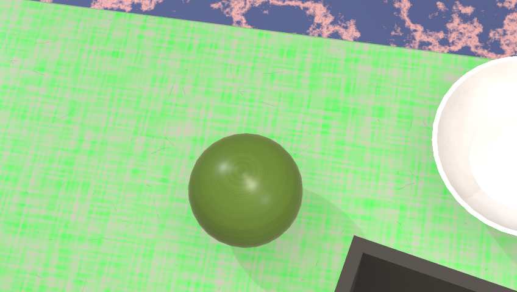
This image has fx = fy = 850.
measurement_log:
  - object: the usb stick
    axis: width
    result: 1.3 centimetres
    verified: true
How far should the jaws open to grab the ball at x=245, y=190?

about 7.1 centimetres

